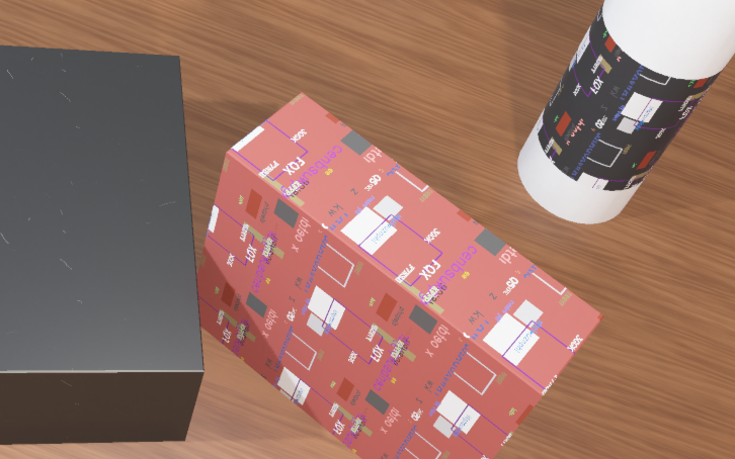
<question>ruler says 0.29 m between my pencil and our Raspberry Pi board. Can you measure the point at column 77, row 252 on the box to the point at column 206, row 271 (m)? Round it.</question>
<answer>It comes to 0.08 m.</answer>
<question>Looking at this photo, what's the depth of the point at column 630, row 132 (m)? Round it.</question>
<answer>0.77 m or so.</answer>
